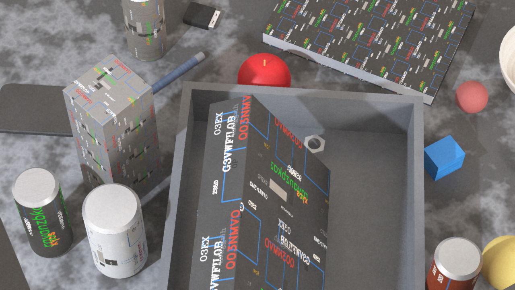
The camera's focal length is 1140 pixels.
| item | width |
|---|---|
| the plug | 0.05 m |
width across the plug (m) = 0.05
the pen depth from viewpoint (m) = 1.66
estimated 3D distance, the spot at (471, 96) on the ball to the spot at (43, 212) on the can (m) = 0.62
